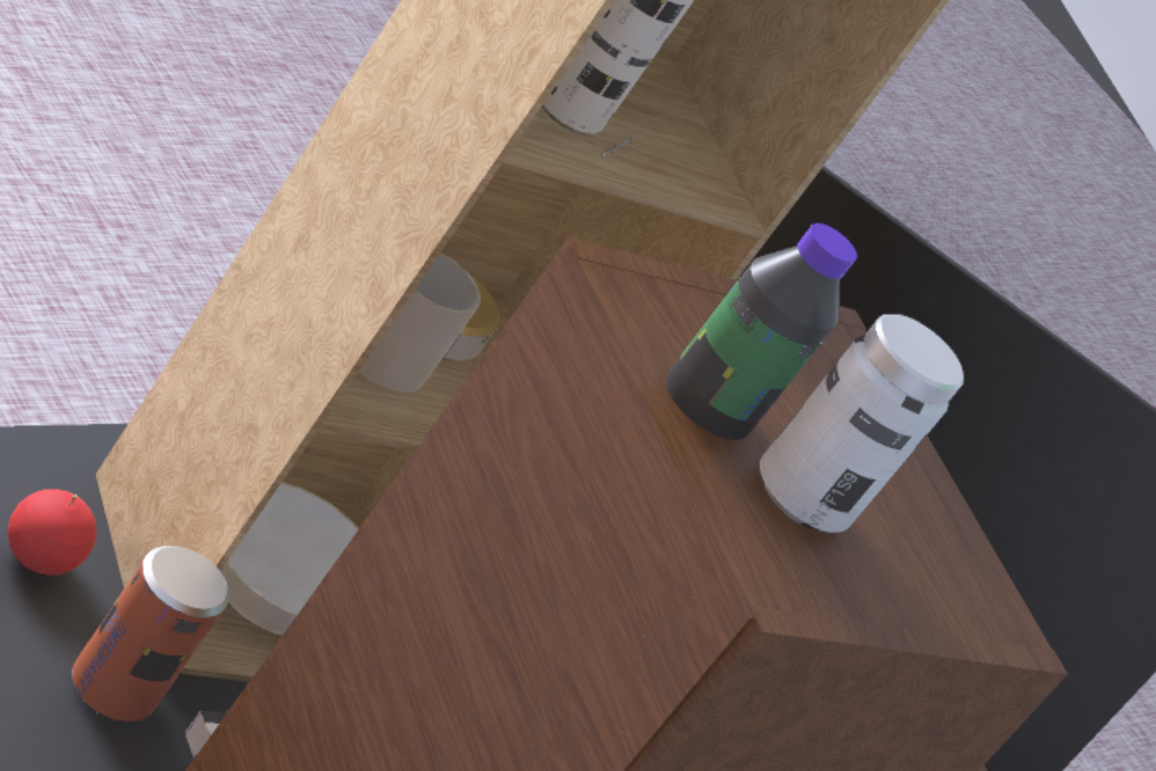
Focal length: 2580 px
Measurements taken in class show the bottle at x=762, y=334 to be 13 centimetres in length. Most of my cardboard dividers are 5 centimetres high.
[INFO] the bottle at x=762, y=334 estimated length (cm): 13
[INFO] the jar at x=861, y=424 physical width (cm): 6
